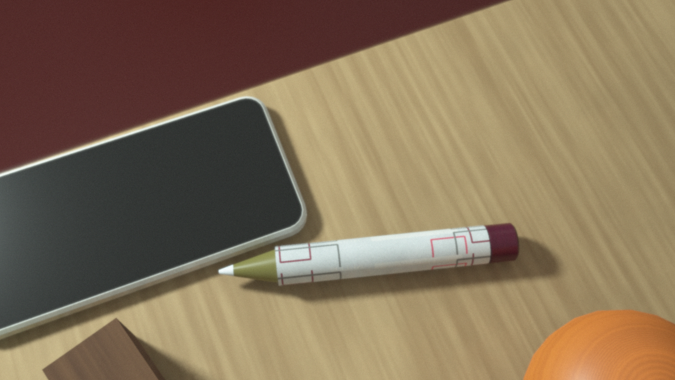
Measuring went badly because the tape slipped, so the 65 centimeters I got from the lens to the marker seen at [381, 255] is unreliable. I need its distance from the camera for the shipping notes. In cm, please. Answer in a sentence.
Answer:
The camera is 32.6 centimeters from the marker seen at [381, 255].
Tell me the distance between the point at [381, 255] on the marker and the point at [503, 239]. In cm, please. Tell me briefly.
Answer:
Looks like 5.4 centimeters.
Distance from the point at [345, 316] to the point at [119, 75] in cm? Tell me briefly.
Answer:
roughly 111.8 centimeters
